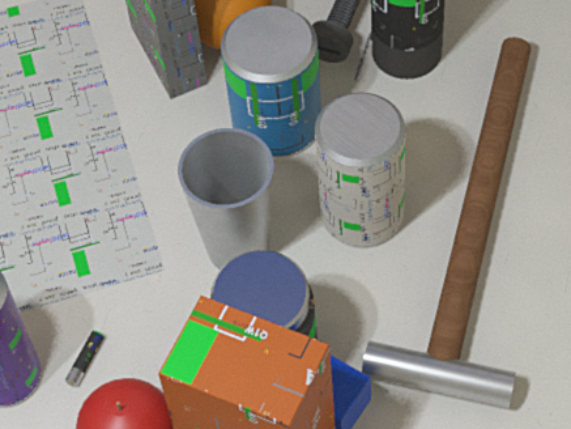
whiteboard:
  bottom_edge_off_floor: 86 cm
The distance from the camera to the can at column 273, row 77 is 117.6 cm.
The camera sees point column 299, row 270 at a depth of 108.8 cm.
